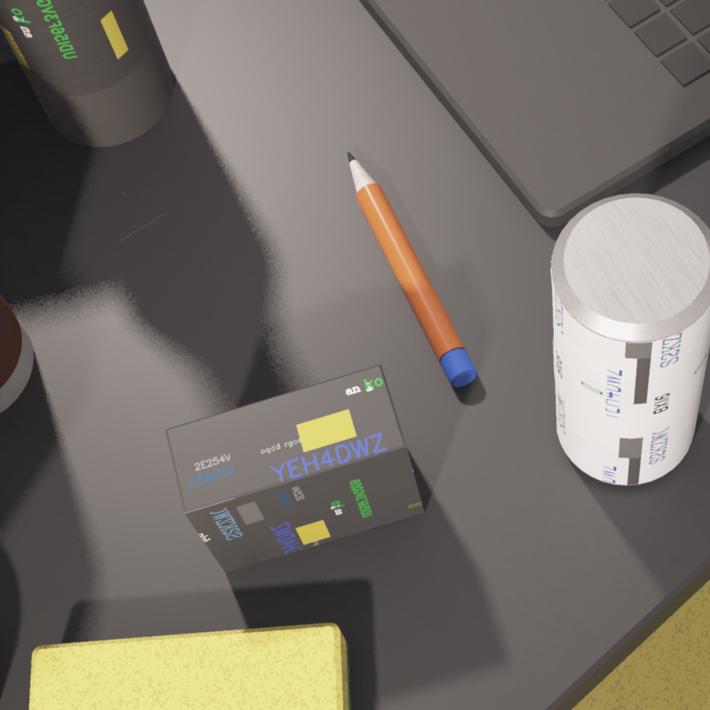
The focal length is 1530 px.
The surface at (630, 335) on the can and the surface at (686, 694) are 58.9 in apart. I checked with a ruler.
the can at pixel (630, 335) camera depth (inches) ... 25.7
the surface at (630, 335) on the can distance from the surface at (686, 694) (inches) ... 58.9
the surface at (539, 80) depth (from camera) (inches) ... 36
